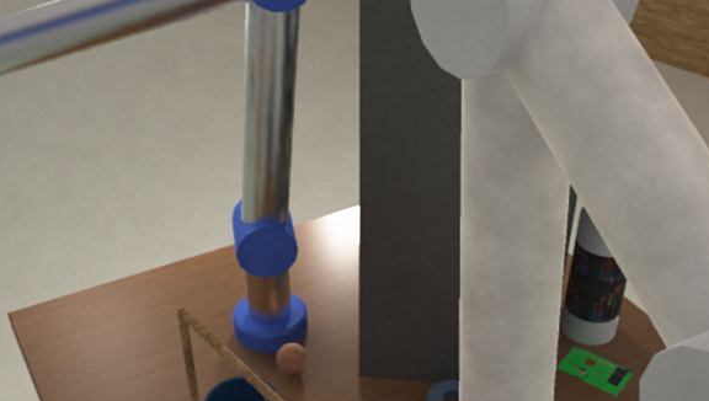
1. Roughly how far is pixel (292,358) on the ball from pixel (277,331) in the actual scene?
5.5 centimetres
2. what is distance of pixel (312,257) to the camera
134.6 centimetres
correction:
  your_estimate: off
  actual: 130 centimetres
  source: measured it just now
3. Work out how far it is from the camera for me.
130 centimetres
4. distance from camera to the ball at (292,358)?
107.1 centimetres
